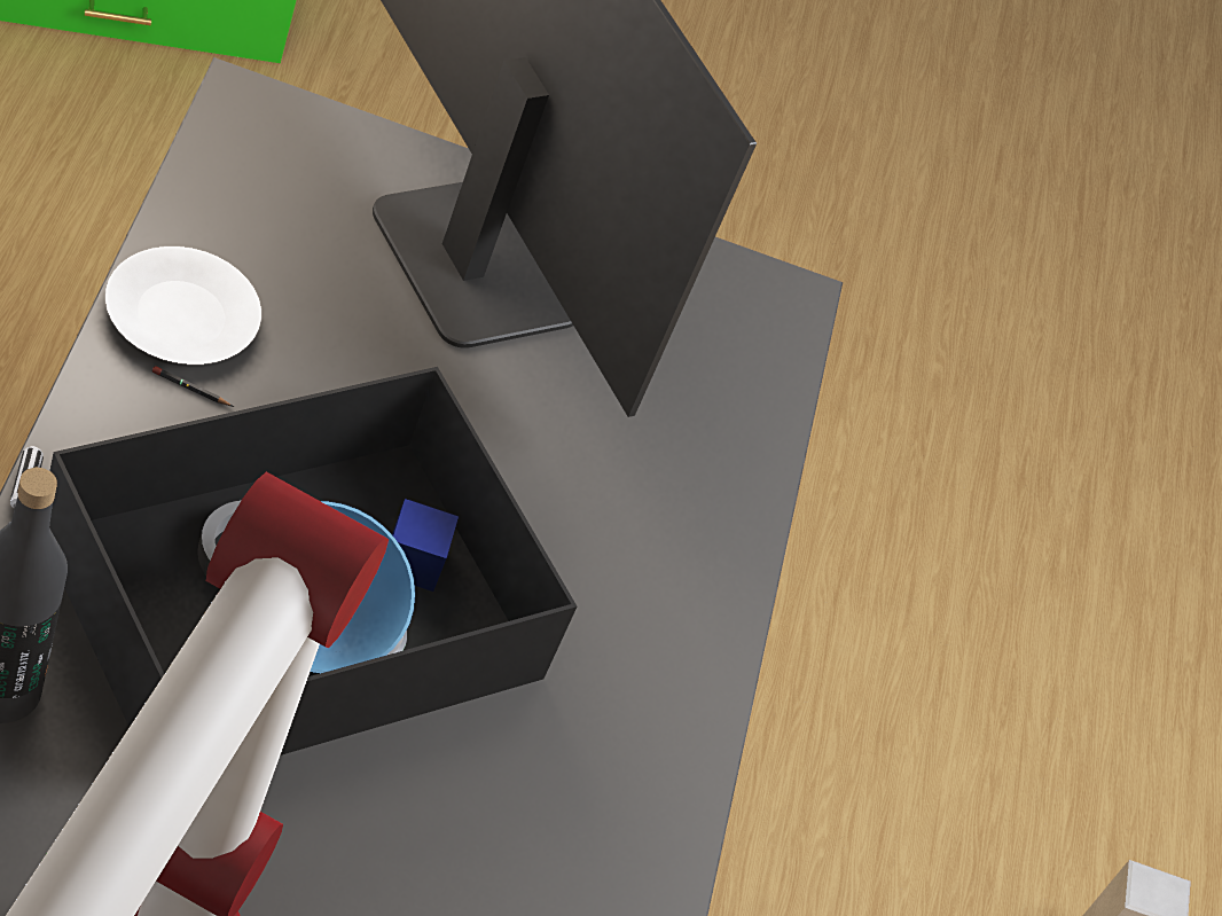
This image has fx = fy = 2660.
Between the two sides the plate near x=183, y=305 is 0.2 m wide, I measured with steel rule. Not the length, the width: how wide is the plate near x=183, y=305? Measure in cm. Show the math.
Real size = 20.0 cm, as given
Answer: 20.0 cm
